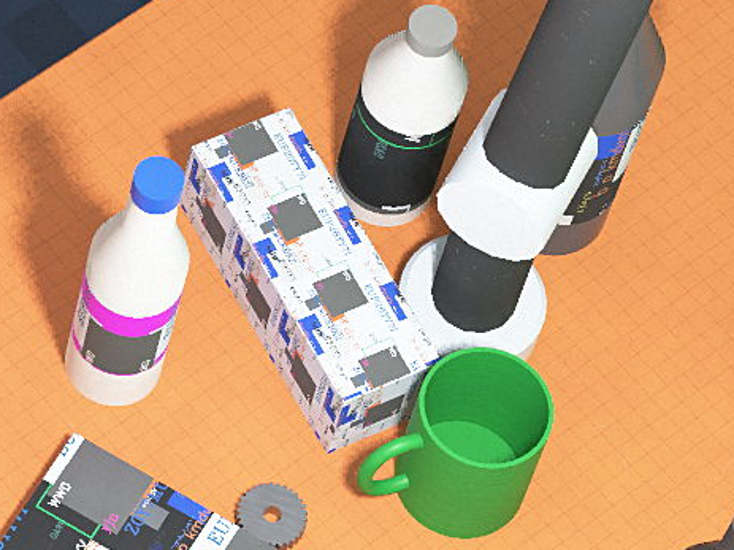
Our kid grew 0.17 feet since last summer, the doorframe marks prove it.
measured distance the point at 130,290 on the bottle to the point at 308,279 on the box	0.5 feet
